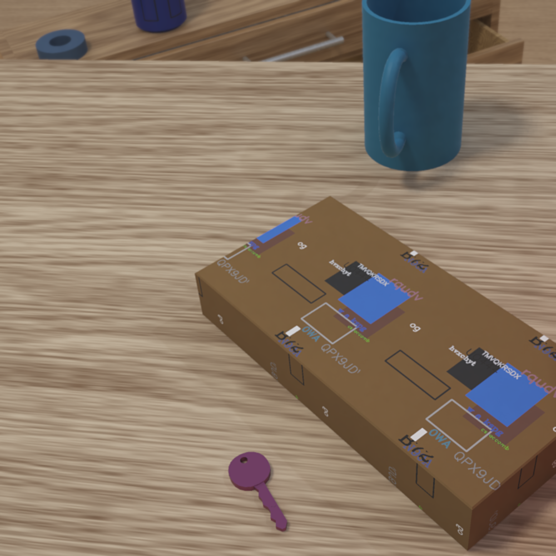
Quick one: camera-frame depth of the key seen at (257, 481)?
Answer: 453mm.
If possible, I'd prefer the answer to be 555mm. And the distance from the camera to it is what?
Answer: 453mm.
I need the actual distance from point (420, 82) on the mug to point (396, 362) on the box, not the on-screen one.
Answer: 222mm.
